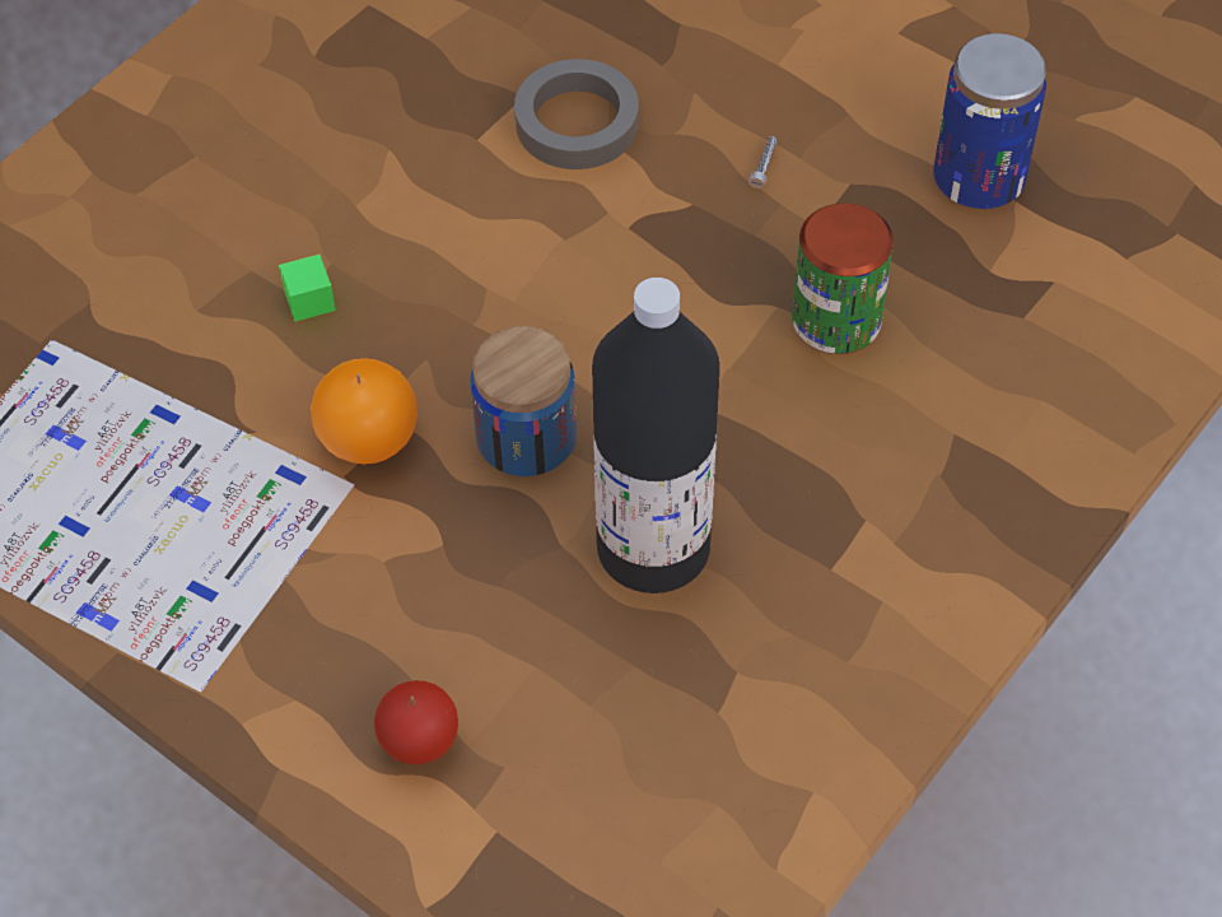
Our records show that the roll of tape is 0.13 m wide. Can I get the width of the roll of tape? 0.13 m
